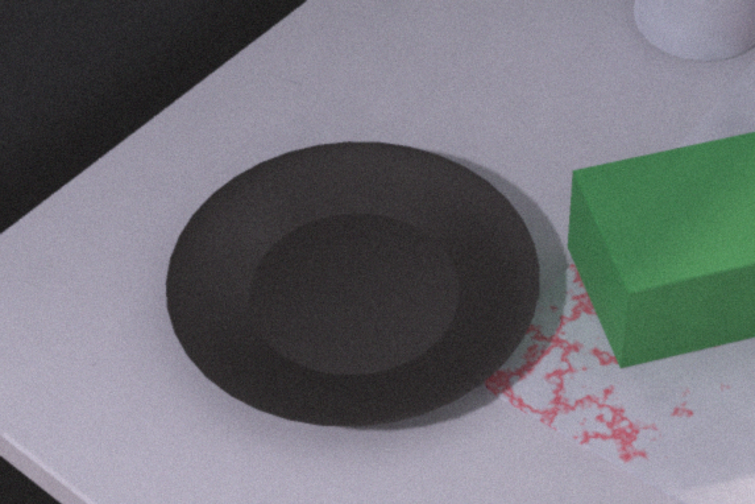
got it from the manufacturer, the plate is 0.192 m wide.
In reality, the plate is 0.192 m wide.
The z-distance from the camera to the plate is 0.936 m.
